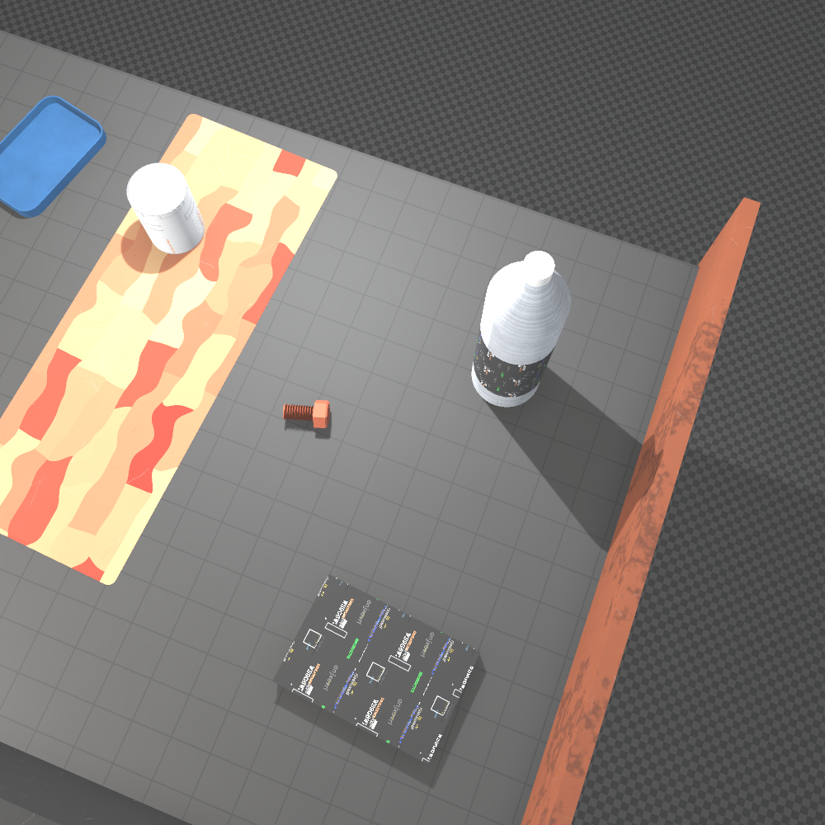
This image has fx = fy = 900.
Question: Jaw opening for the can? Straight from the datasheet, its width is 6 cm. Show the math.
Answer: True size ≈ 6.0 cm (your figure)
So the width is 6.0 cm.
